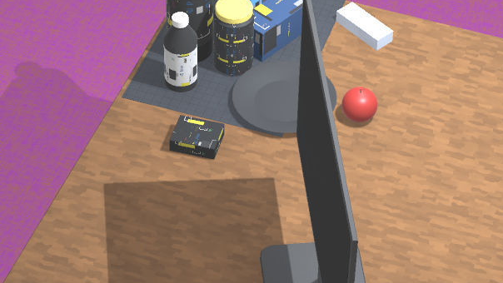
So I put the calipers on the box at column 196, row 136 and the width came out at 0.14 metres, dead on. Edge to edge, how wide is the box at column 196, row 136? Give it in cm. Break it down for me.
Physical span = 14.0 cm (from the question)
There's nothing to calculate: the width is 14.0 cm.
